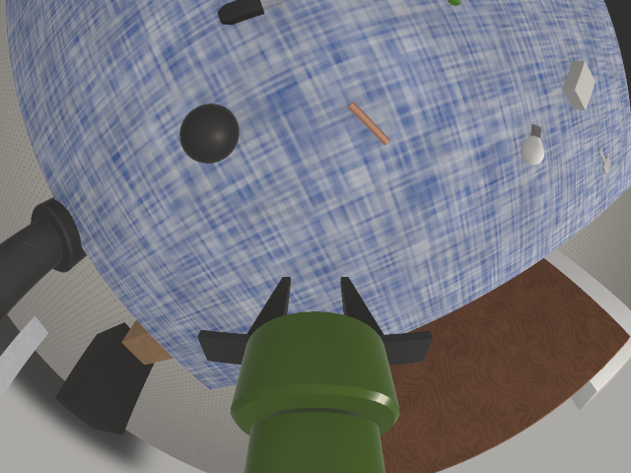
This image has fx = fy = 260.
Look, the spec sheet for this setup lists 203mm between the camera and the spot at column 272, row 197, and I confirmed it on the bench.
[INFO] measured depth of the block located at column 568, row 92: 150mm
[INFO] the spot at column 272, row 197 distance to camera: 203mm
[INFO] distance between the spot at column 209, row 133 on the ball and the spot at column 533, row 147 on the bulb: 267mm
